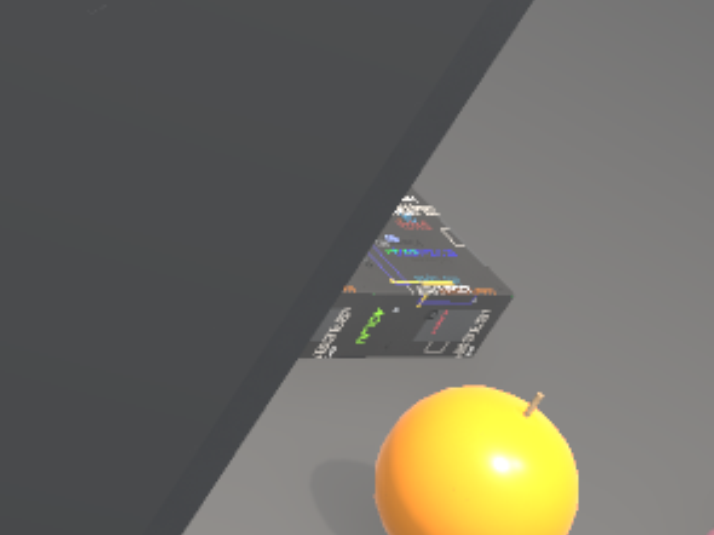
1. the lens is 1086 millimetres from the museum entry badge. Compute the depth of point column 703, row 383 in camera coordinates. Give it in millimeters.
1576
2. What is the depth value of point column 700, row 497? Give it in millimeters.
1476
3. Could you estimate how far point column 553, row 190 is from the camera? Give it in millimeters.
1670
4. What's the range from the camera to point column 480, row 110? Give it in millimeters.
1704
